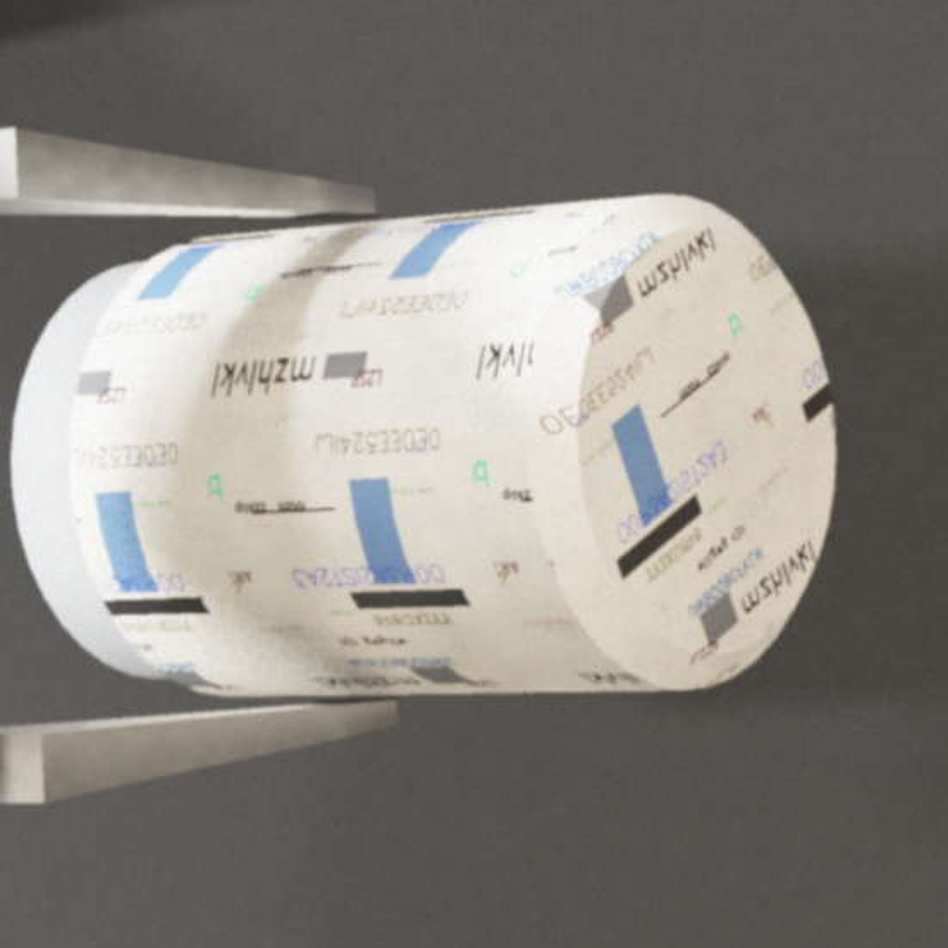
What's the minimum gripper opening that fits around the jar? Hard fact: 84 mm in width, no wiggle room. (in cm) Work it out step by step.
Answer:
Real size ≈ 8.4 cm (your figure)
No estimate is needed, so the answer is 8.4 cm.
